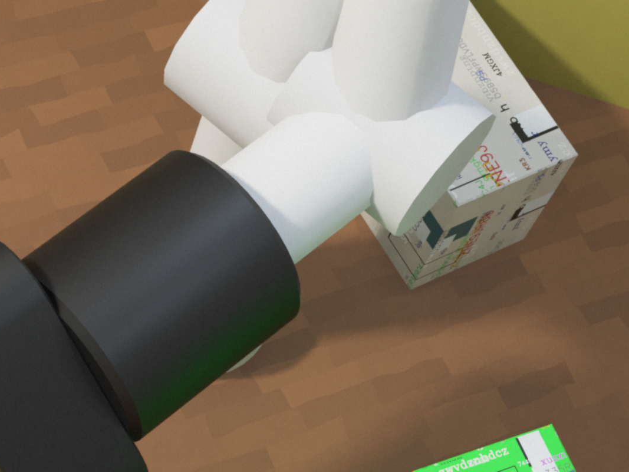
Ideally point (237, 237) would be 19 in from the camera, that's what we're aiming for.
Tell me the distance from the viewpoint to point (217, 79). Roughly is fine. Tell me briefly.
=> It's 28 in away.
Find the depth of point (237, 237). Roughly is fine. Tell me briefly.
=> It's about 26 in away.
